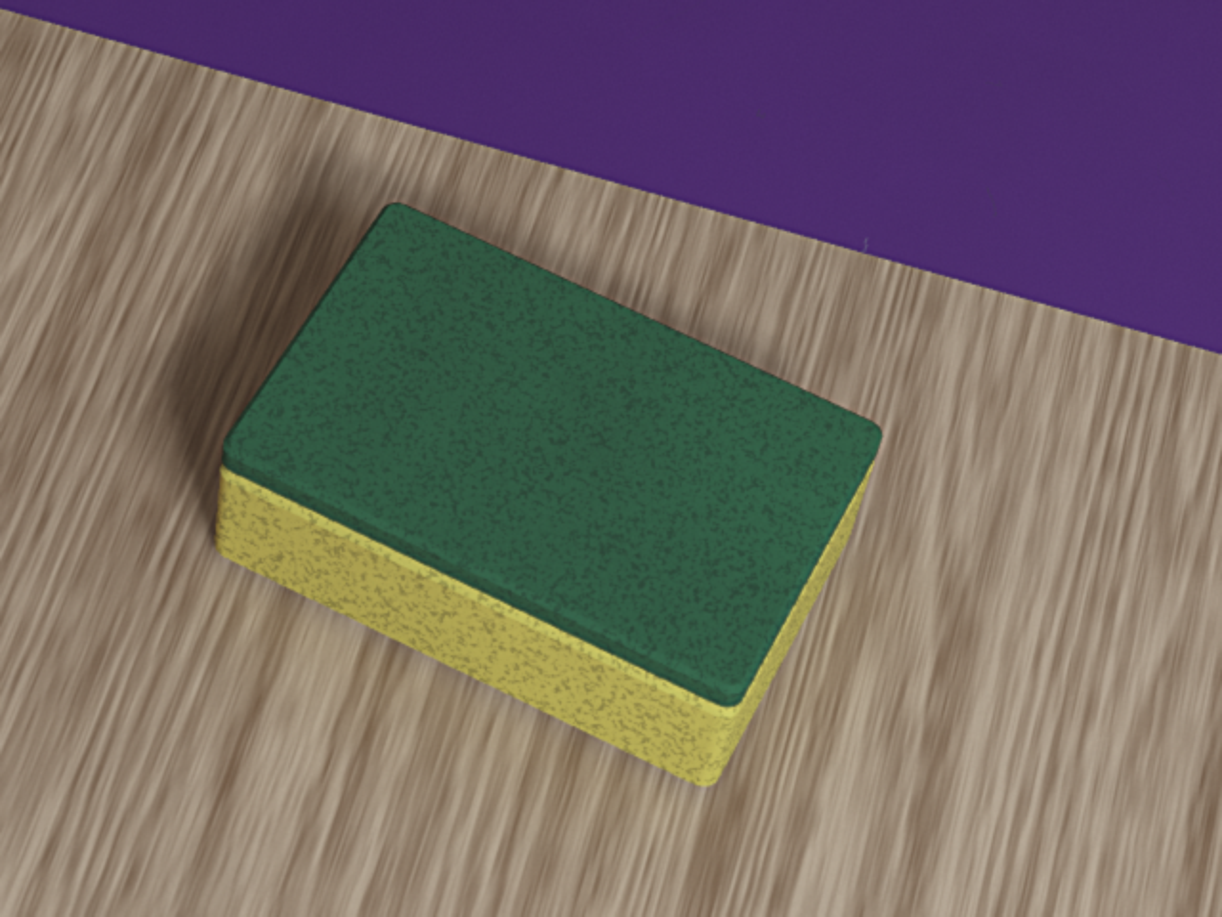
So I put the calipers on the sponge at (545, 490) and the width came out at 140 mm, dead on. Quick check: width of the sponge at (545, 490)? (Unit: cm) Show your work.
True size ≈ 14.0 cm, as given
No estimate is needed, so the answer is 14.0 cm.
